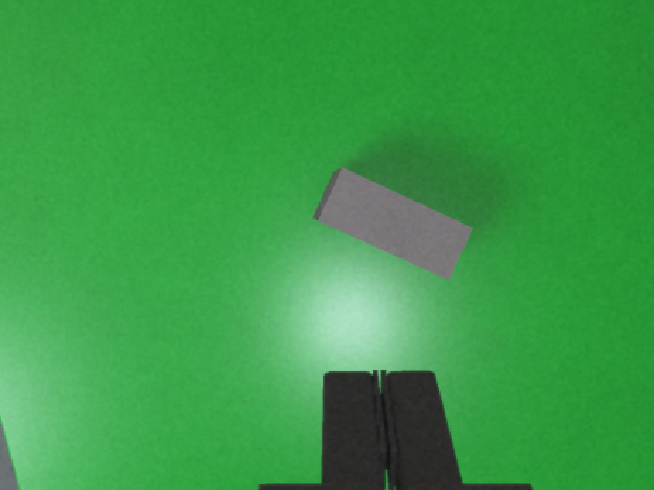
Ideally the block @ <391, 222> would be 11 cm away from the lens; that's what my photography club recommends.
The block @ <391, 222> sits 27.7 cm from the camera.
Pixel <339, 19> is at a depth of 30.9 cm.
